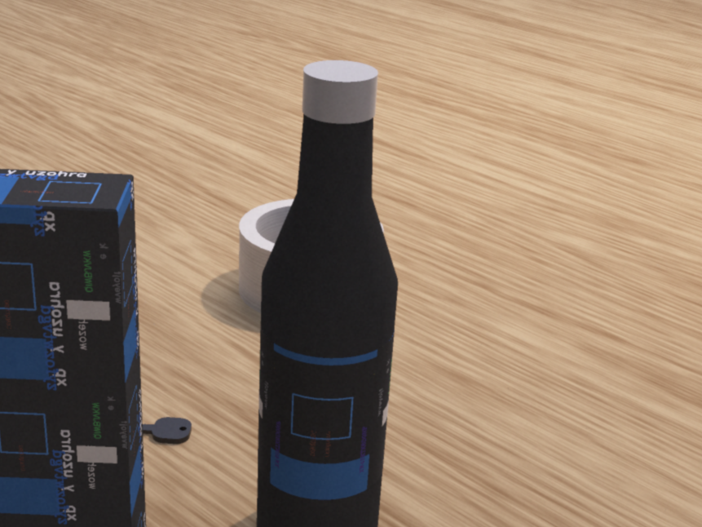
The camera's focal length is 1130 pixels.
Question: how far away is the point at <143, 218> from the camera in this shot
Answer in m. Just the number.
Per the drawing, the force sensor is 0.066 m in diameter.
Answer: 0.882

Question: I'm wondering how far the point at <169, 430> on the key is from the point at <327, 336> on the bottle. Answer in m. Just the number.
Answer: 0.18

